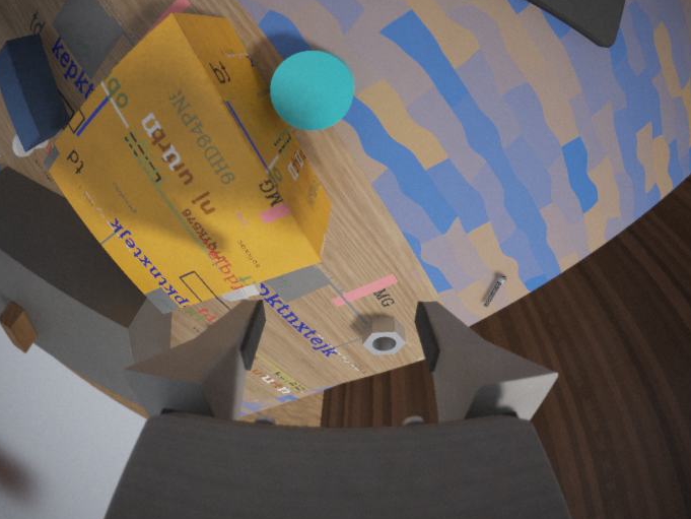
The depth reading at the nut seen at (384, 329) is 24.6 cm.
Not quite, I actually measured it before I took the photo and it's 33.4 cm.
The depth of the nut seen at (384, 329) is 33.4 cm.
